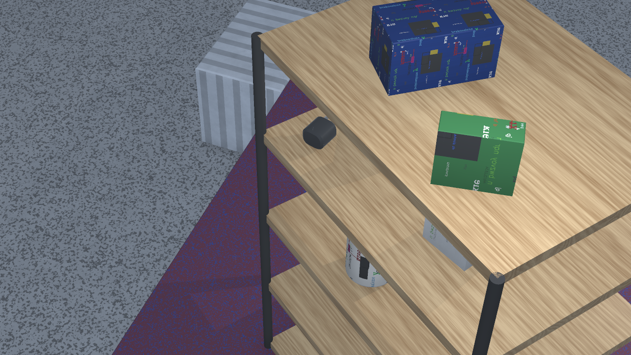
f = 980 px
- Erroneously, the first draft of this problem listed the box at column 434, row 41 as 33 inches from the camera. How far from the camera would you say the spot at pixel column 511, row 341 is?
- 40 inches from the camera.
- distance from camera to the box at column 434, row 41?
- Roughly 40.1 inches from the viewpoint.
